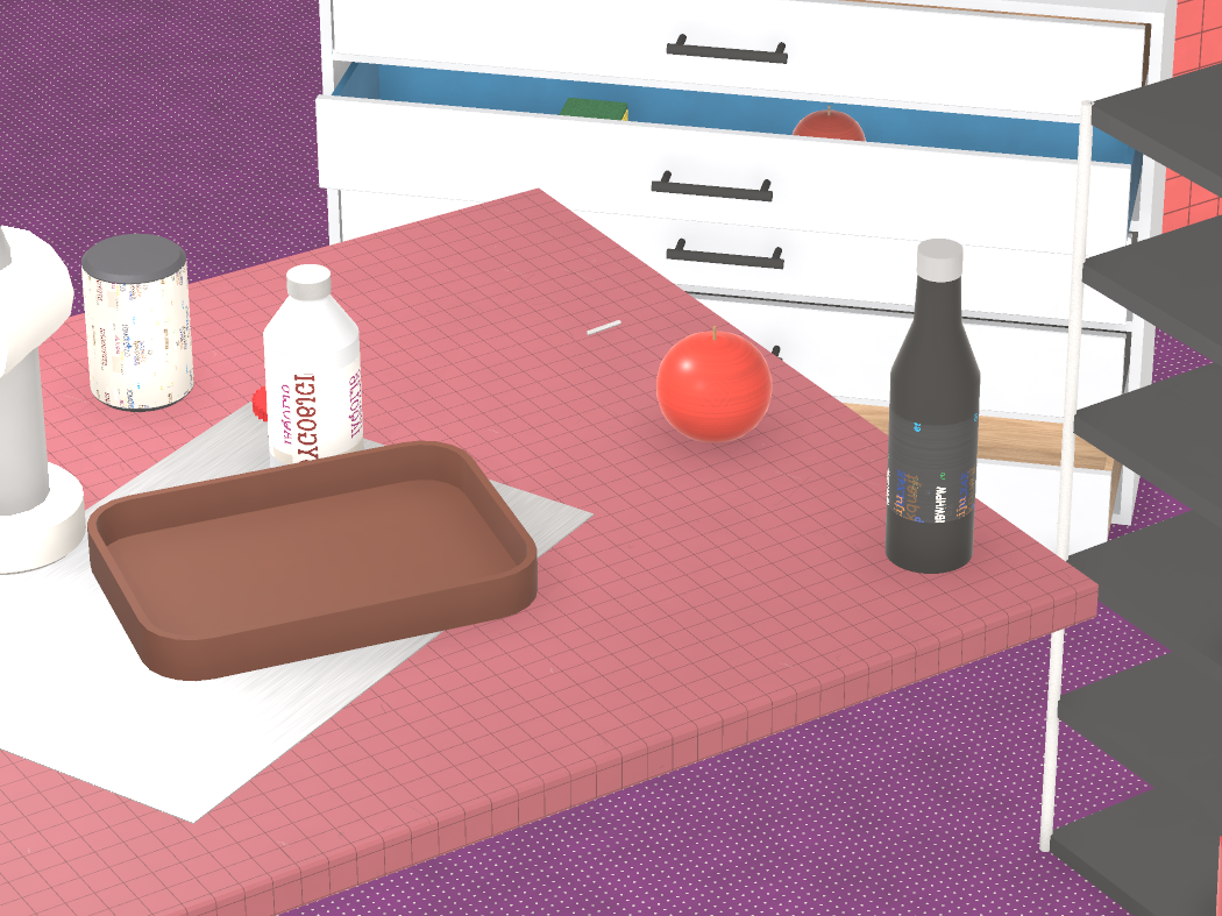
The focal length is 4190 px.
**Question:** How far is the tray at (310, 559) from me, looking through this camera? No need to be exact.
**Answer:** 9 feet

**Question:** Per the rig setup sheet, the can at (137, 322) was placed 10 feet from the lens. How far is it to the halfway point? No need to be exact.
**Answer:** 5 feet

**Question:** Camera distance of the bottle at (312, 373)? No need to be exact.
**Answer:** 10 feet

